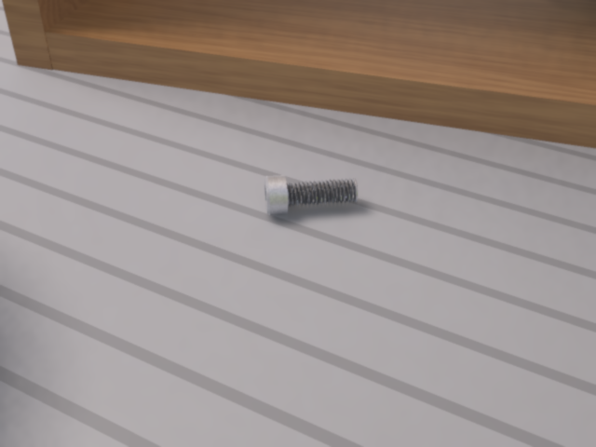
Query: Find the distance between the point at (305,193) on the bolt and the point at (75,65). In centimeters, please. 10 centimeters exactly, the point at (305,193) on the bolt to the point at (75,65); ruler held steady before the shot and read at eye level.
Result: 10 centimeters
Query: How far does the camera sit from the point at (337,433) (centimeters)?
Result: 12.1 centimeters
